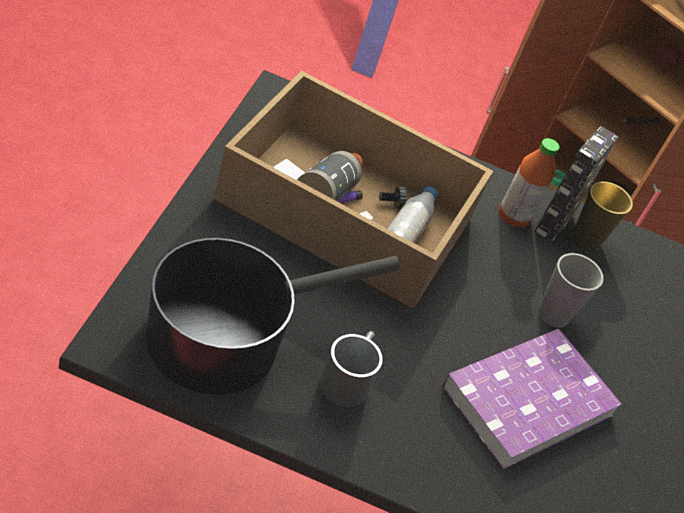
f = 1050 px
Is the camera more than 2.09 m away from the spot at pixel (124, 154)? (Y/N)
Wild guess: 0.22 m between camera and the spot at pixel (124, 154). Y
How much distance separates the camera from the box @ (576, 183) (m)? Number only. 1.79
